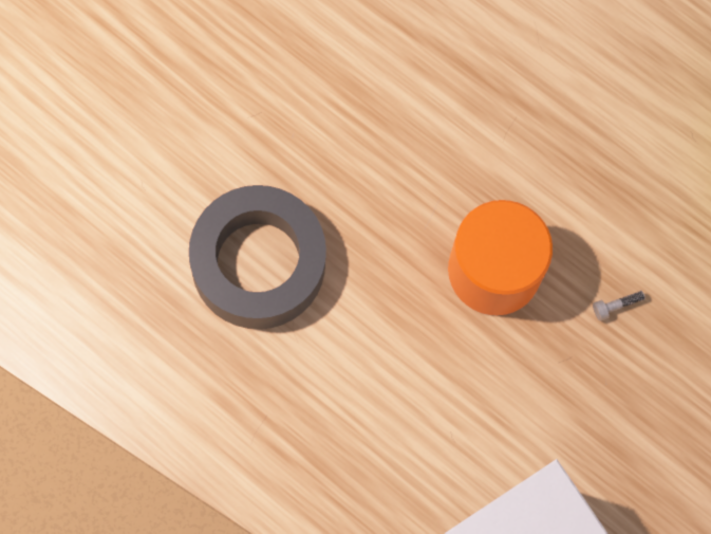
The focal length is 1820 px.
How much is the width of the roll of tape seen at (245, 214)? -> 5.2 centimetres.
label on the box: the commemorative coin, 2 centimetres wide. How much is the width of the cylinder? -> 3.5 centimetres.
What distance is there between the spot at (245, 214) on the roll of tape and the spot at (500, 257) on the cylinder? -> 10 centimetres.
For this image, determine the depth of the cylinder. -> 67.4 centimetres.
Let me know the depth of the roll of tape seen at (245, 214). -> 70 centimetres.
